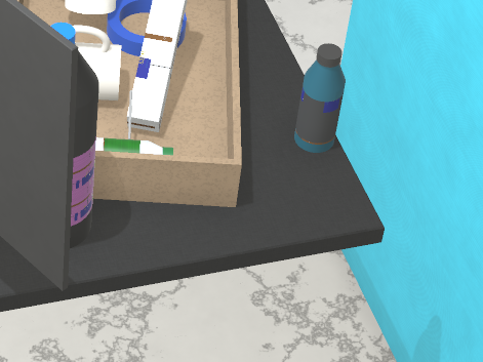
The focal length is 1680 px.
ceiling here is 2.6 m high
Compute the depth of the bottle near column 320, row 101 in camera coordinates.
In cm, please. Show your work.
Actual size ≈ 4.8 cm
Opposite edges: (302, 94), (340, 101)
Size in the image = √((340 − 302)² + (101 − 94)²) = 39 px
Distance from the camera = focal length × actual size ÷ size in the image = 1680 × 4.8 ÷ 39 = 206.8 cm
